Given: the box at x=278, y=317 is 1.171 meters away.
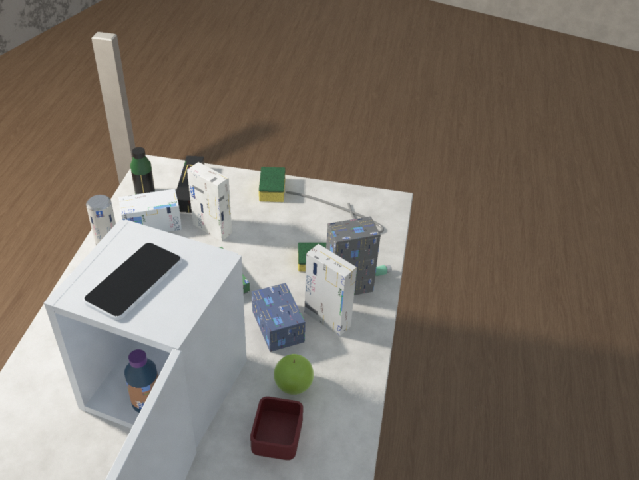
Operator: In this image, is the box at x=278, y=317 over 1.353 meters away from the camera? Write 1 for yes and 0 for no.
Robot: 0
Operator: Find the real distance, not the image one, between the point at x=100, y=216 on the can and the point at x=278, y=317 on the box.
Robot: It comes to 0.38 meters.
